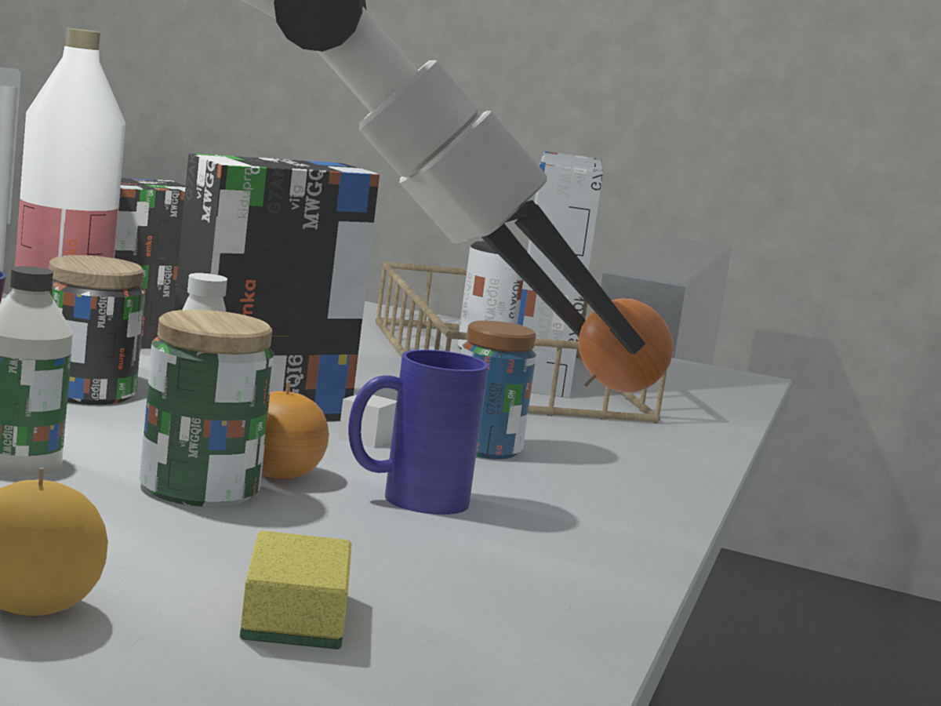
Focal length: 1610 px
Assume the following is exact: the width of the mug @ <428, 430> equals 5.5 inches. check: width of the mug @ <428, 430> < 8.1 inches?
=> Yep.
